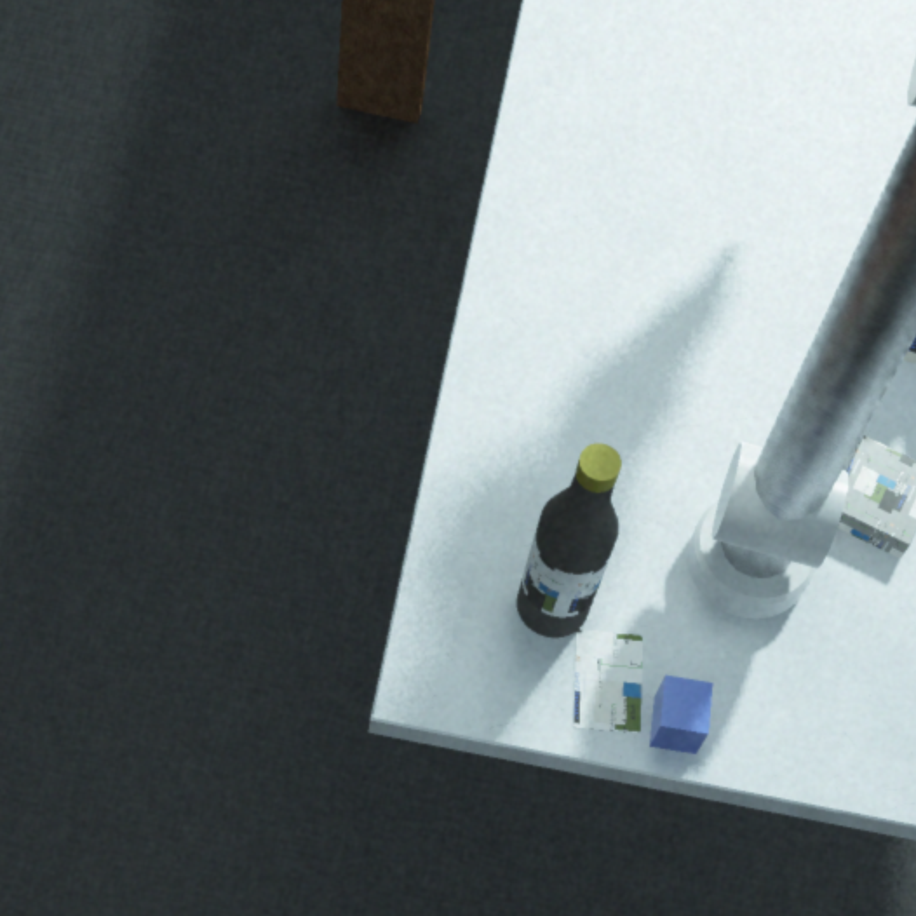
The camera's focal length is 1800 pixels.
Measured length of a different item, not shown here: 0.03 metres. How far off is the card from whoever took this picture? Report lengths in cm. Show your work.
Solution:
Physical size ≈ 5.3 cm
Opposite edges: (574, 679), (641, 682)
Size in the image = √((641 − 574)² + (682 − 679)²) = 67 px
Depth = focal length × physical size ÷ size in the image = 1800 × 5.3 ÷ 67 = 142.4 cm
